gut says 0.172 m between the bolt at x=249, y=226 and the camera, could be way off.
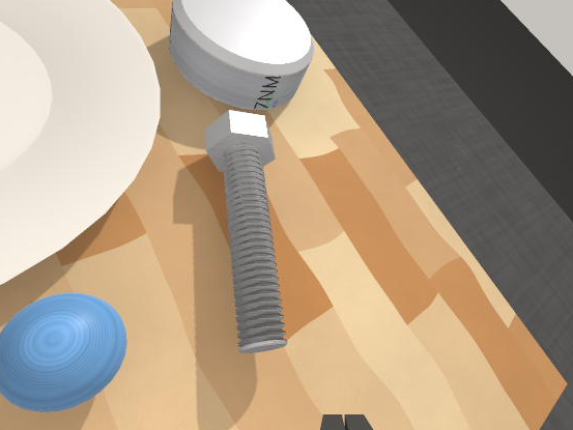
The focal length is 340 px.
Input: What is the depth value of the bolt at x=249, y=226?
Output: about 0.15 m
